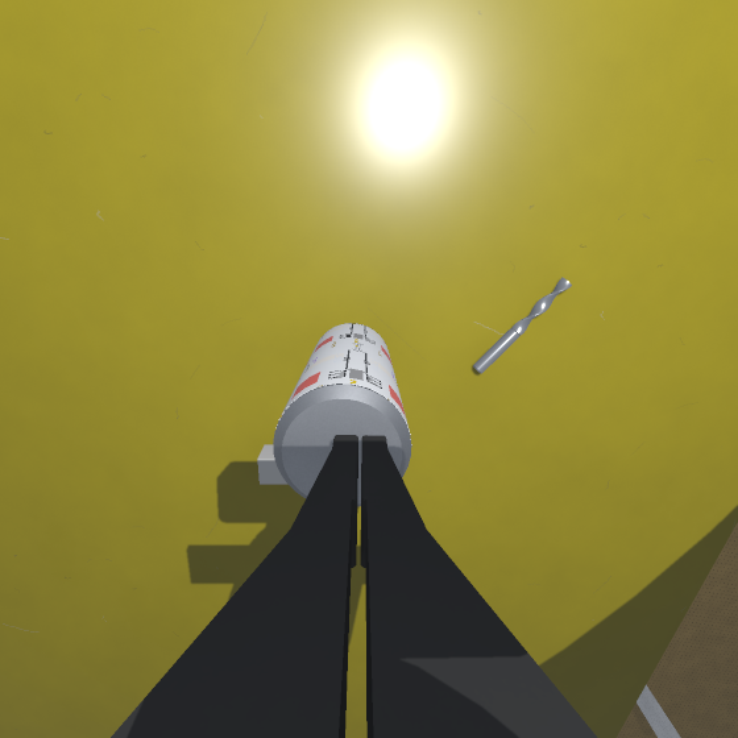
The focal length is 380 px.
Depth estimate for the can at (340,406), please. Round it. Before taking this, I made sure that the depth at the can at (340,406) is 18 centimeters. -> 18 centimeters
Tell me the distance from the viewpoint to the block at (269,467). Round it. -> About 36 centimeters
